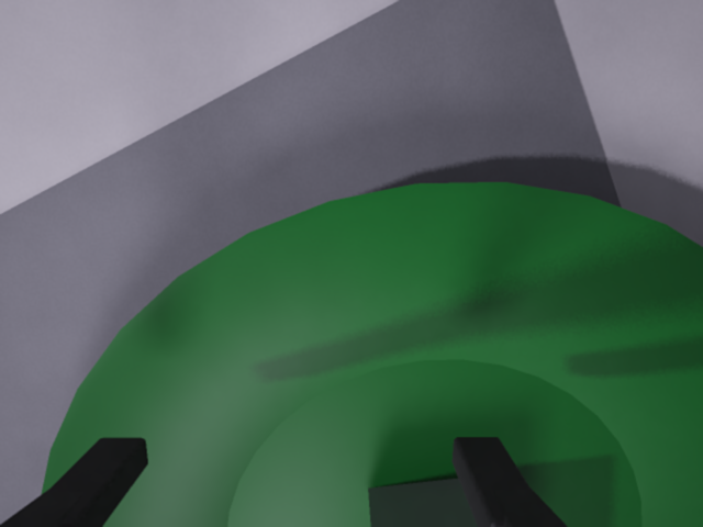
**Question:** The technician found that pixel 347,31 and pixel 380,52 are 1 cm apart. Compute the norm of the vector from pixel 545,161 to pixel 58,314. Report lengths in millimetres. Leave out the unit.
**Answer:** 150

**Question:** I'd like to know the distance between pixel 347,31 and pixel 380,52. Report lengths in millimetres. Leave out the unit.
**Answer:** 10

